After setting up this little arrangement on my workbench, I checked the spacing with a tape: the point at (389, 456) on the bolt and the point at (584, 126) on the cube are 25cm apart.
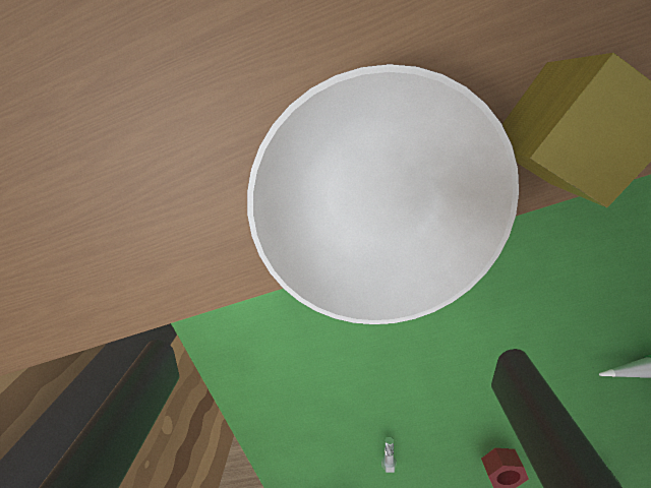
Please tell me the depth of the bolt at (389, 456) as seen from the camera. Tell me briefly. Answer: 26.1cm.
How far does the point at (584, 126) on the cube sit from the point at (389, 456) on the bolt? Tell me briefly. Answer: Straight line: 25cm.
